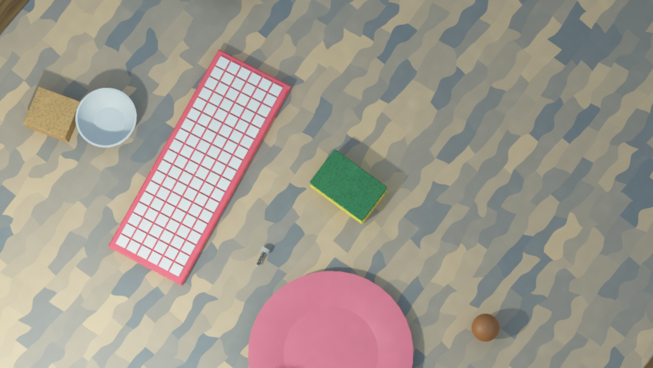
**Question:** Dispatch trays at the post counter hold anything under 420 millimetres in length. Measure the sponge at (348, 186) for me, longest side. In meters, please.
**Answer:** Approx. 0.1 m.

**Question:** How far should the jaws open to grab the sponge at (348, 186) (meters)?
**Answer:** Approx. 0.07 m.

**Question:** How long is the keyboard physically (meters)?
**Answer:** Approx. 0.36 m.

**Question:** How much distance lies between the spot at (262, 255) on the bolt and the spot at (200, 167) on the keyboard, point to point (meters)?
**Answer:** Approx. 0.17 m.

